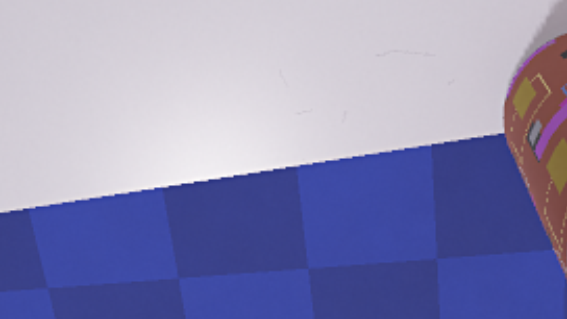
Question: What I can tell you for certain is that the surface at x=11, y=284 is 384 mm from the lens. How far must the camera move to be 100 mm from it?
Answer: 284 mm.

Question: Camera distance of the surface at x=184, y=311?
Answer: 383 mm.

